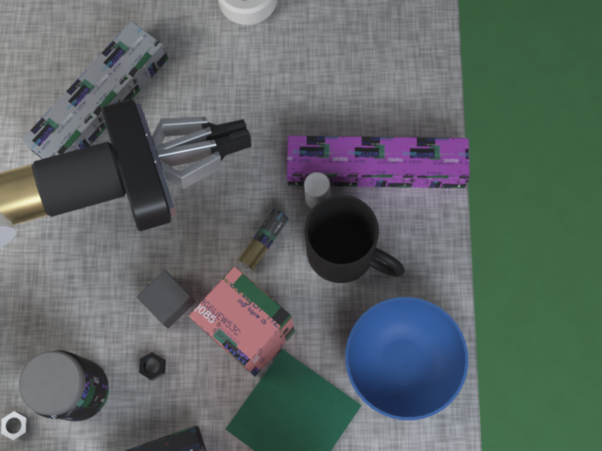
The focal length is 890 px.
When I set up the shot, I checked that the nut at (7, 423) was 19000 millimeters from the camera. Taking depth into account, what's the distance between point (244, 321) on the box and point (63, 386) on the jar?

183 millimeters.

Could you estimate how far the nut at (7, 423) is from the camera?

19000 millimeters can't be right. It looks like about 937 millimeters.

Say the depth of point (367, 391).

920 millimeters.

